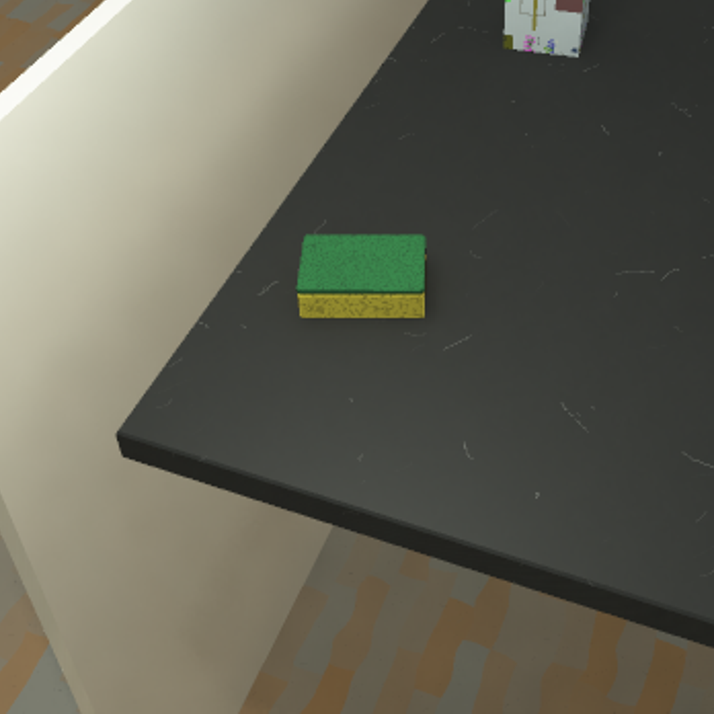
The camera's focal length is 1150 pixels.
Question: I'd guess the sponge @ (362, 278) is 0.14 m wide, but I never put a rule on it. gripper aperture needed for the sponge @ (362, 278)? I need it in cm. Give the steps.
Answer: Distance ≈ 89.2 cm
Edge pixels: (362, 236), (362, 316)
Span in pixels = 316 - 236 = 80 px
Physical span = distance × span in pixels / focal length = 89.2 × 80 / 1150 = 6.2 cm
